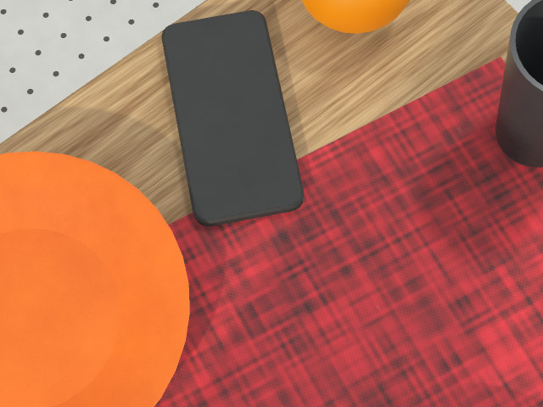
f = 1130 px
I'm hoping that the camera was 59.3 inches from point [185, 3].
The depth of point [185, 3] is 66 inches.
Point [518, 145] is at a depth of 26.9 inches.
